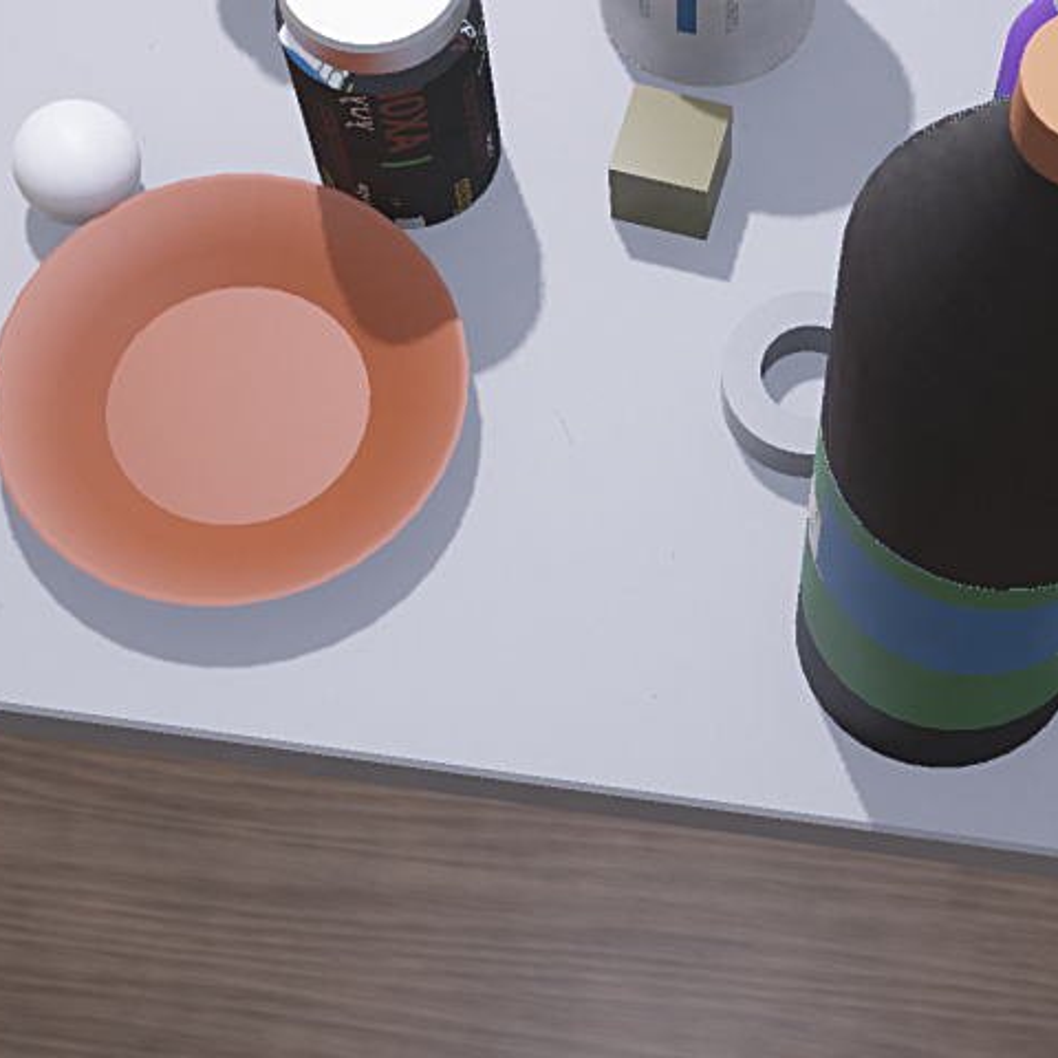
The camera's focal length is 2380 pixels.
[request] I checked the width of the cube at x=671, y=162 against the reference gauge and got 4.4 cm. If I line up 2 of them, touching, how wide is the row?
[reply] 8.8 cm
